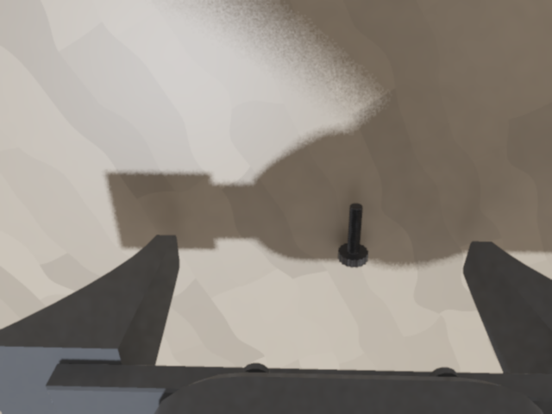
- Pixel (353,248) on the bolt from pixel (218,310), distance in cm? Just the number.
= 5.6
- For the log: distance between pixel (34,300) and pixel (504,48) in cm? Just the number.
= 16.9
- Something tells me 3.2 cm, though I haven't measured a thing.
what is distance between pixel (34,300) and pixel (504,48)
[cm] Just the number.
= 16.9
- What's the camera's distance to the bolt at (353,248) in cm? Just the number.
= 13.4
